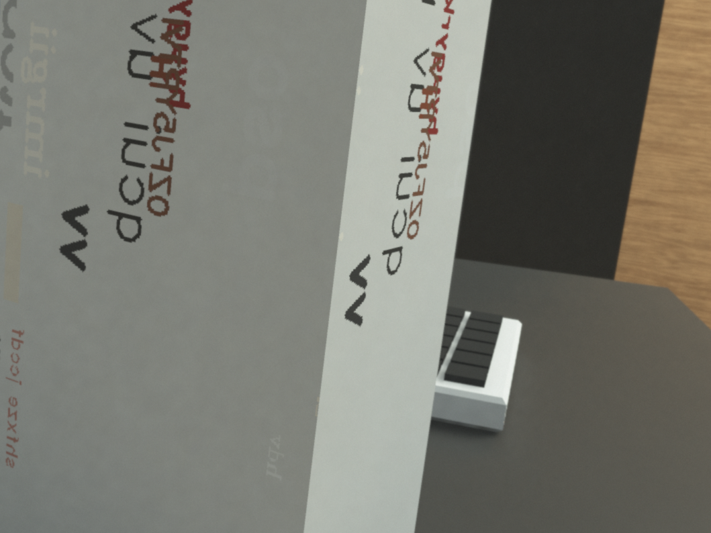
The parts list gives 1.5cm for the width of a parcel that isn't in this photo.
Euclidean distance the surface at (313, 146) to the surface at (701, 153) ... 312cm
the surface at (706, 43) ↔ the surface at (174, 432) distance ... 312cm
